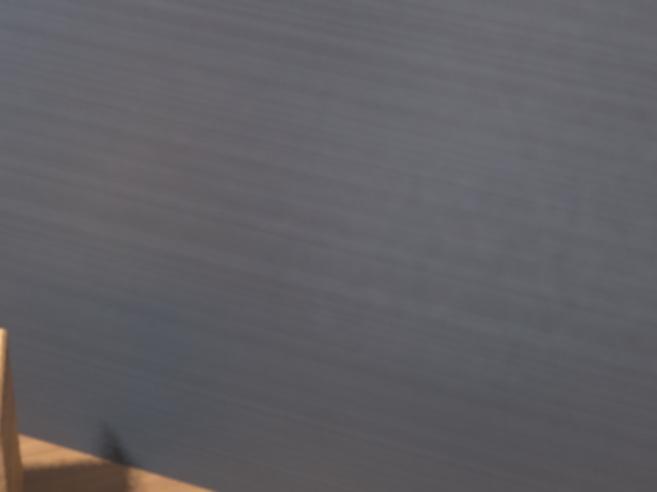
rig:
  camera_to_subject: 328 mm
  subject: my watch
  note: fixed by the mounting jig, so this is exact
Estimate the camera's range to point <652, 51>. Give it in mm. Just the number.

484

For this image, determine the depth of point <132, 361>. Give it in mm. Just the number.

589

